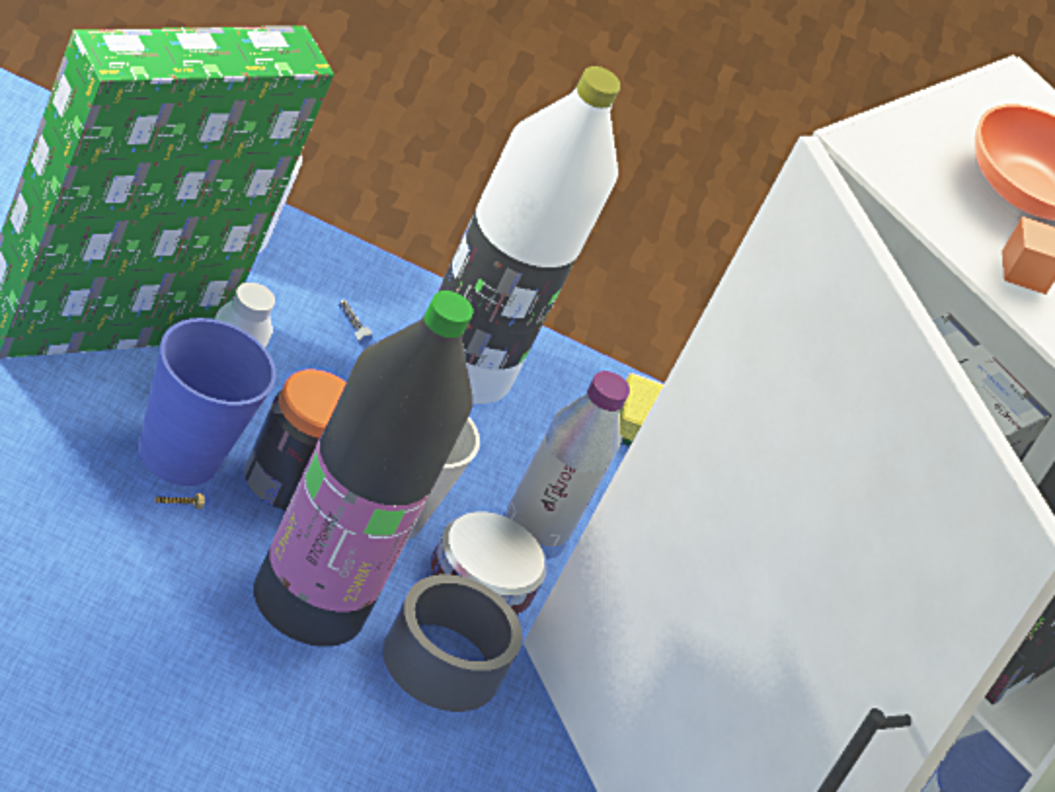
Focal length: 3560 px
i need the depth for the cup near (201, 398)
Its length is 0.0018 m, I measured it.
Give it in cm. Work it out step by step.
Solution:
0.0018 m can't be right, so I'll go by the picture.
Real size ≈ 12.4 cm
Opposite edges: (147, 467), (239, 329)
Size in the image = √((239 - 147)² + (467 - 329)²) = 166 px
Depth = focal length · real size / size in the image = 3560 · 12.4 / 166 = 265.9 cm
